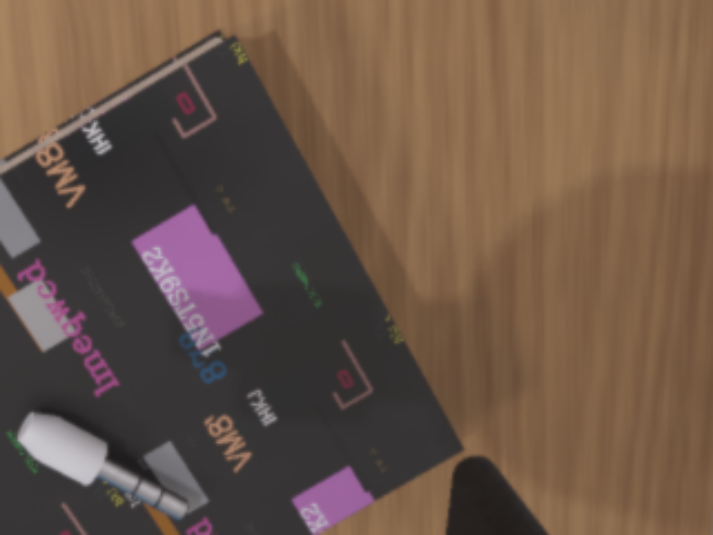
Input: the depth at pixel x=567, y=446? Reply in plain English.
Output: Its depth is about 33.1 cm.
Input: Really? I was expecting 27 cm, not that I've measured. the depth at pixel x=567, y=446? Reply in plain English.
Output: Depth: 33.1 cm.
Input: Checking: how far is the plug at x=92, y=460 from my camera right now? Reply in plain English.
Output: Its depth is about 24.1 cm.
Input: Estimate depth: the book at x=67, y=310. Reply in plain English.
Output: The depth is 23.8 cm.
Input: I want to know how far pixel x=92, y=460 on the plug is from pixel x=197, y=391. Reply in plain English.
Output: About 3.5 cm apart.
